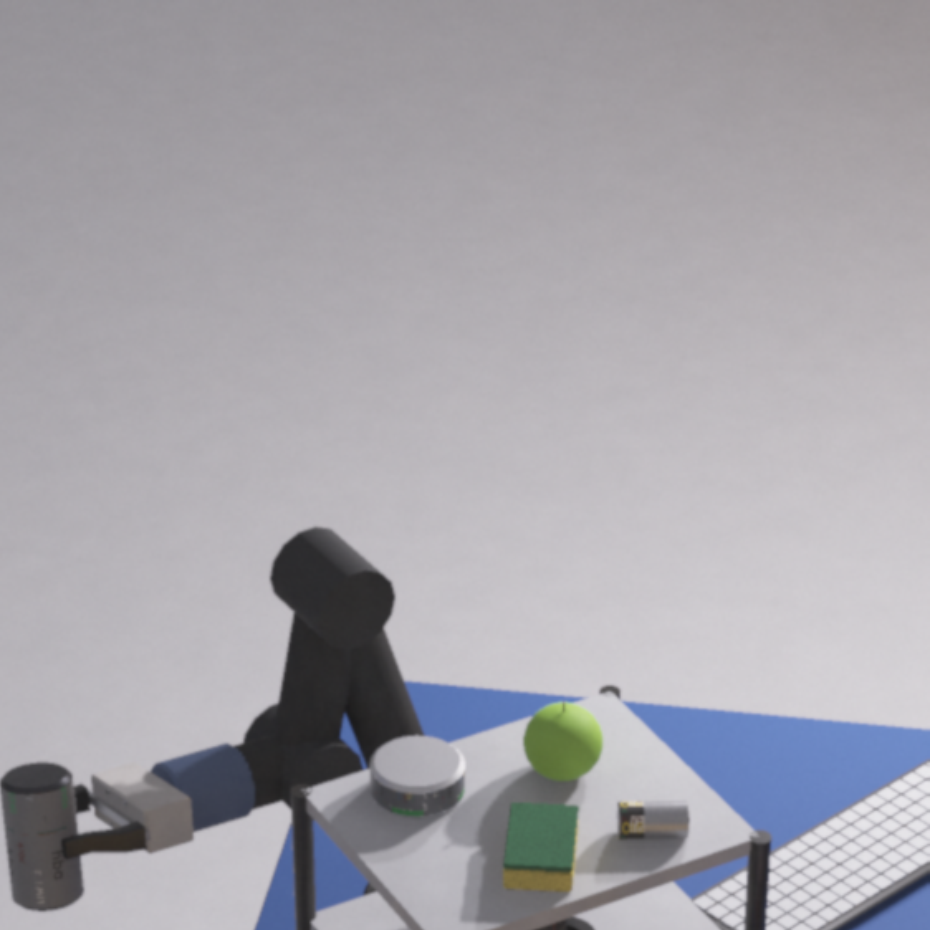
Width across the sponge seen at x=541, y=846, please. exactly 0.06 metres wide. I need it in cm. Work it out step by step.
Actual span ≈ 6.0 cm (your figure)
Answer: 6.0 cm
